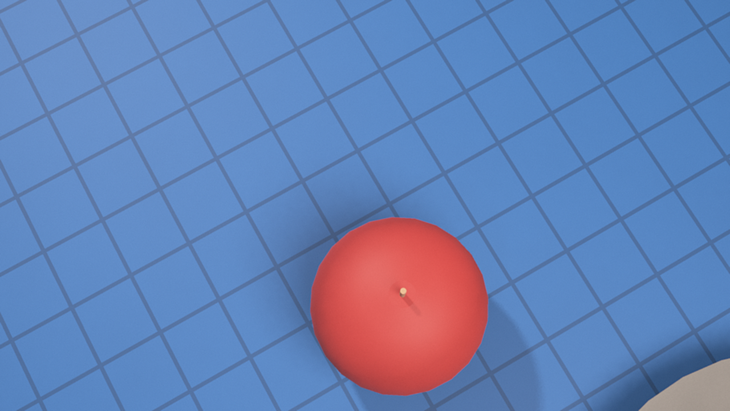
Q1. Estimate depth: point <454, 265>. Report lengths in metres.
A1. The camera is 0.387 metres from point <454, 265>.

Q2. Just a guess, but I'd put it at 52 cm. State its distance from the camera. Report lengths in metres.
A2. Roughly 0.387 metres.

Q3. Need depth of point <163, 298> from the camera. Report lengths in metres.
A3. 0.452 metres, roughly.

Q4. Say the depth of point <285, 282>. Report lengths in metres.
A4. Approximately 0.454 metres.

